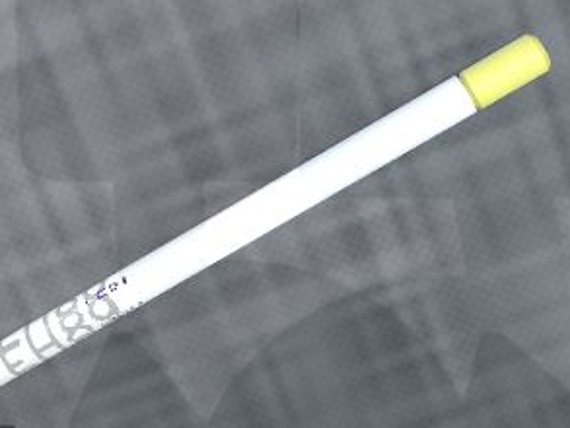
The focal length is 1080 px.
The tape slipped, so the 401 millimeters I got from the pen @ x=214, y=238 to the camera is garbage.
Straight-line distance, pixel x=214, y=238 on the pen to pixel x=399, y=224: 35 millimeters.
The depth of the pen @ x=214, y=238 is 193 millimeters.
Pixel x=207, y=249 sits 193 millimeters from the camera.
